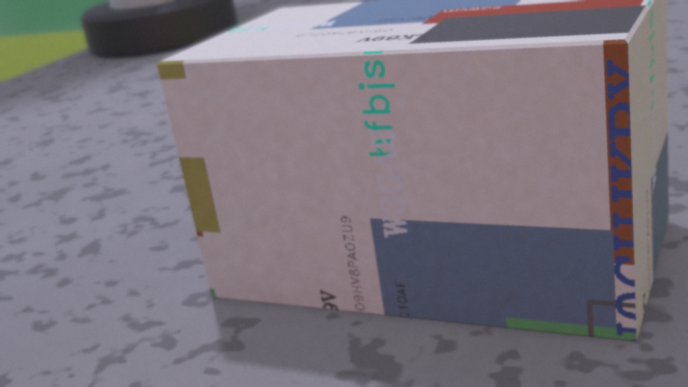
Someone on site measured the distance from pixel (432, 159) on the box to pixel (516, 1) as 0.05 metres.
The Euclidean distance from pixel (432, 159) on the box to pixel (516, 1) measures 0.05 metres.
